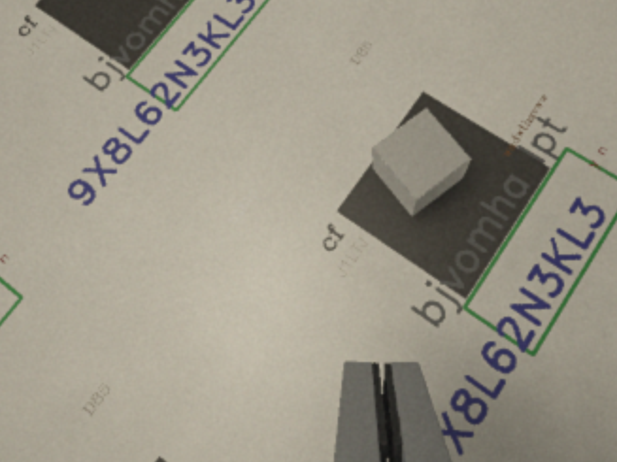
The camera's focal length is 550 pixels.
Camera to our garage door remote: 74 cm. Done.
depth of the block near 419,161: 22 cm.
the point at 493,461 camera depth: 22 cm.
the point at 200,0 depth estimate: 28 cm.
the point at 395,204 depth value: 25 cm.
